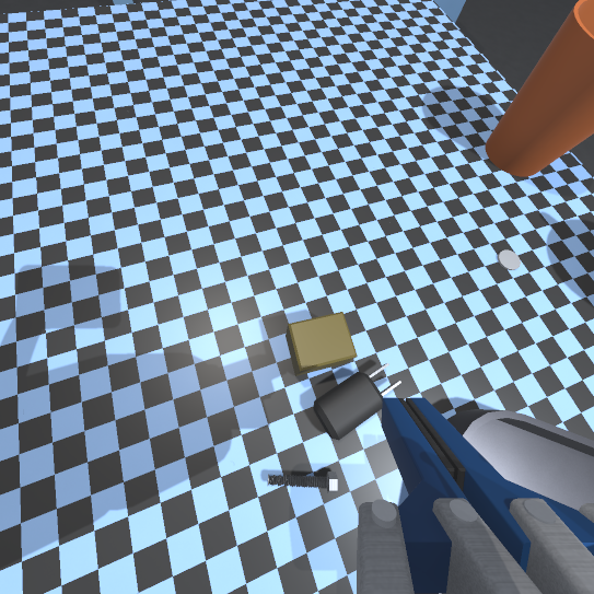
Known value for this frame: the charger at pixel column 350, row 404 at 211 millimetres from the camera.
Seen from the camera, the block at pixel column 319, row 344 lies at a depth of 207 millimetres.
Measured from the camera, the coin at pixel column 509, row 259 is 303 millimetres away.
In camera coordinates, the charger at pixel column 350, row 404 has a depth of 211 millimetres.
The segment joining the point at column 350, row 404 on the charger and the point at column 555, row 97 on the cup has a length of 363 millimetres.
